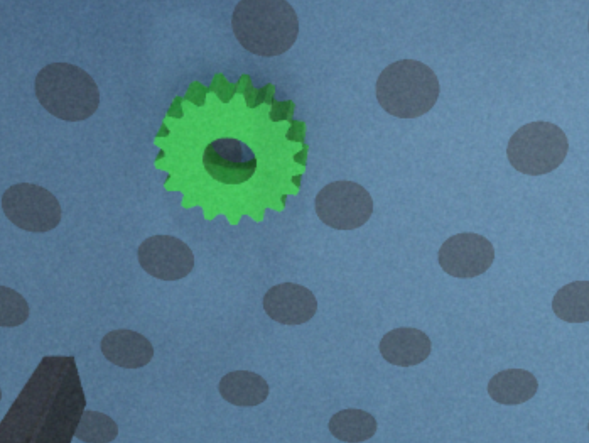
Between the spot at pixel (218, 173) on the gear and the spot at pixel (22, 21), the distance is 6.1 cm.
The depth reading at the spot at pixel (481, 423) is 27.8 cm.
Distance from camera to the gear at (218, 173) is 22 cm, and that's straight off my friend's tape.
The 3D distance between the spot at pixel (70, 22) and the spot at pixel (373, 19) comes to 7.5 cm.
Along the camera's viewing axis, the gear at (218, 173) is 22 cm out.
